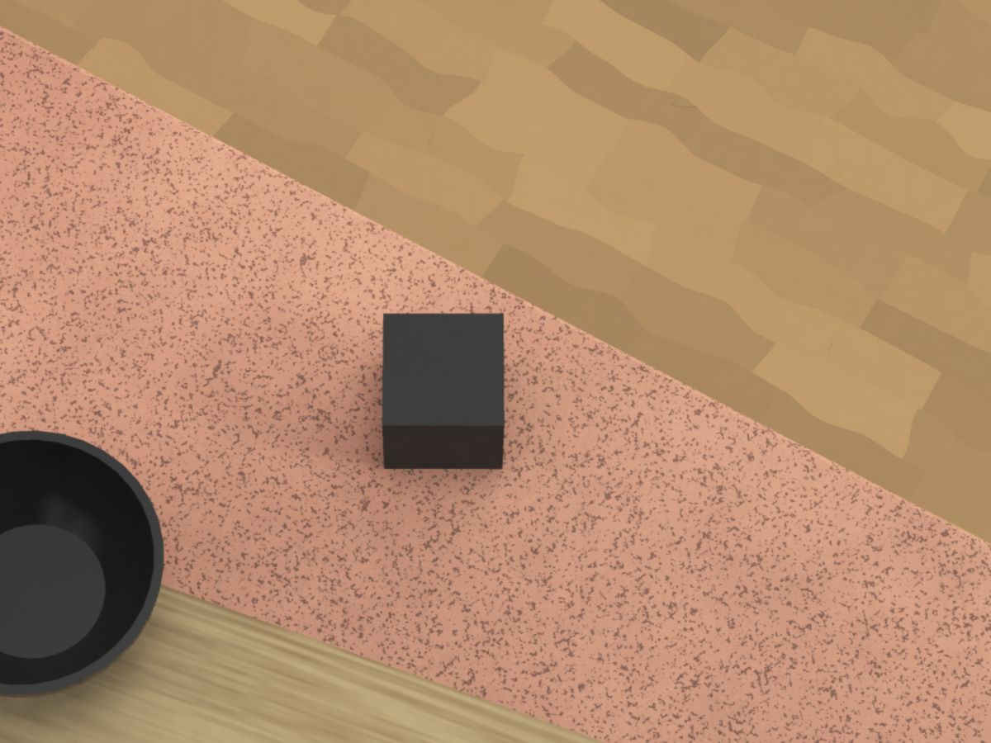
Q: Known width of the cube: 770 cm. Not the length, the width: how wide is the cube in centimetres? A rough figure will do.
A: That 770 cm doesn't fit this picture. I'd estimate 4 cm.
